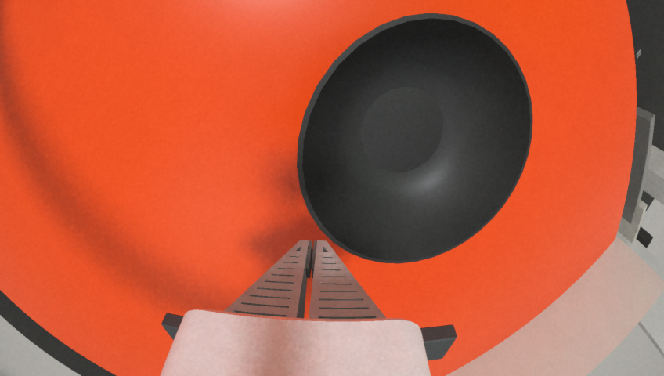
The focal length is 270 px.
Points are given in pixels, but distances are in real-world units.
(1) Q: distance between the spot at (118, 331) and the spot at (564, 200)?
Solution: Approximately 685 millimeters
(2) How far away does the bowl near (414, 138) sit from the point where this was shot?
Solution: Approximately 209 millimeters
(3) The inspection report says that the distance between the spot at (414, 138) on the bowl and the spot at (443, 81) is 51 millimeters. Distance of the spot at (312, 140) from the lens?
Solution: Approximately 159 millimeters
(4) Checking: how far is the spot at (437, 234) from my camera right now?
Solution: Approximately 211 millimeters
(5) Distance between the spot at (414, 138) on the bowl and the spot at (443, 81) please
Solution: 51 millimeters
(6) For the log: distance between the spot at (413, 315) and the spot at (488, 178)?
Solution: Approximately 235 millimeters
